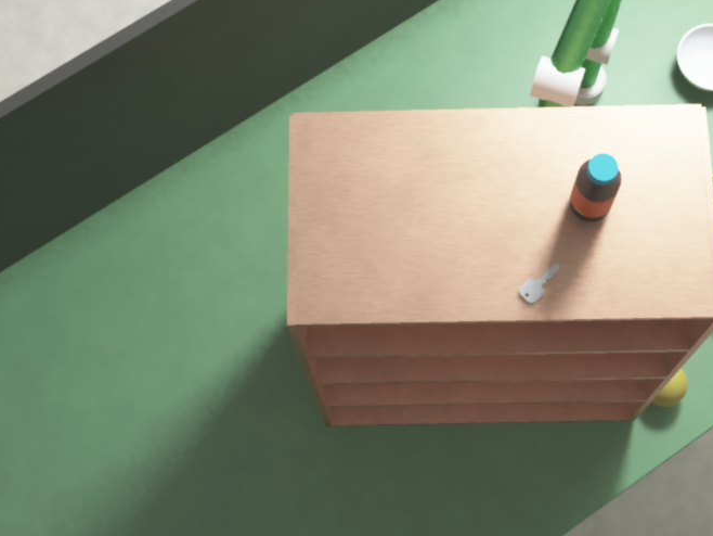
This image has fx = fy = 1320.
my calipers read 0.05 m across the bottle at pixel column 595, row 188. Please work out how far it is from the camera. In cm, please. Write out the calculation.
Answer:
Real size = 5.0 cm (as stated)
Endpoints: (576, 180), (616, 194)
Size in pixels = √((616 − 576)² + (194 − 180)²) = 42 px
Distance from the camera = focal length × real size / size in pixels = 1320 × 5.0 / 42 = 157.1 cm
